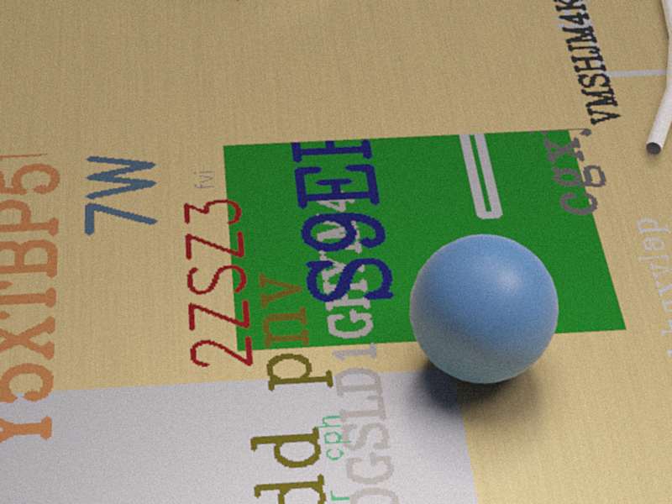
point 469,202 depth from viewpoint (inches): 24
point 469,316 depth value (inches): 20
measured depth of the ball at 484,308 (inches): 20
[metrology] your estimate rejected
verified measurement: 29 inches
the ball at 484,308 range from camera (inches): 29
